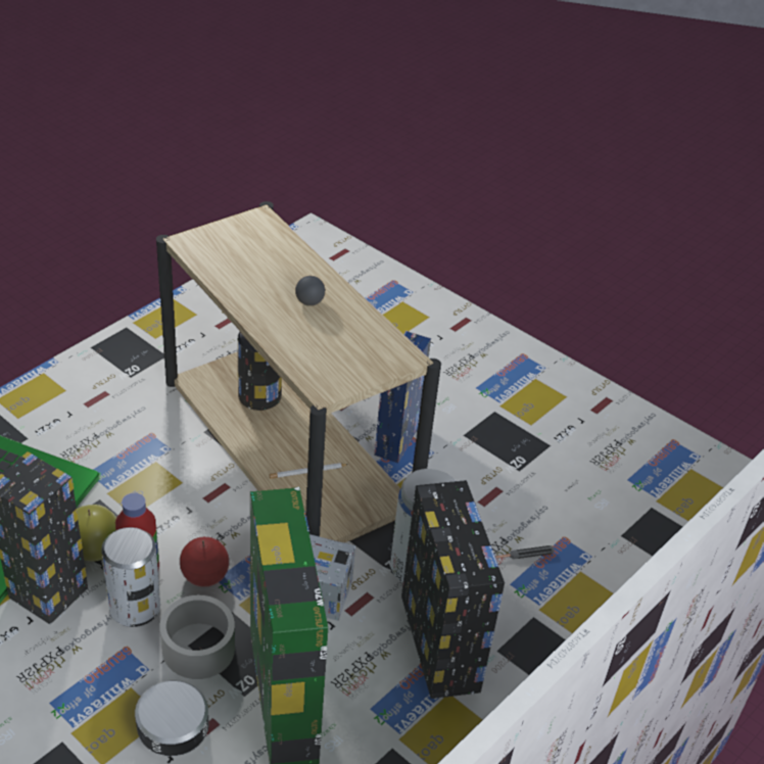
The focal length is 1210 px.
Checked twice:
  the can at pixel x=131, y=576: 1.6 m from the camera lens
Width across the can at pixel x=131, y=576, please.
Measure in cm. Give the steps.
Depth ≈ 160.0 cm (your figure)
Edges: (105, 579), (157, 575)
Size in pixels = √((157 − 105)² + (579 − 575)²) = 52 px
Physical size = depth × size in pixels / focal length = 160.0 × 52 / 1210 = 6.9 cm
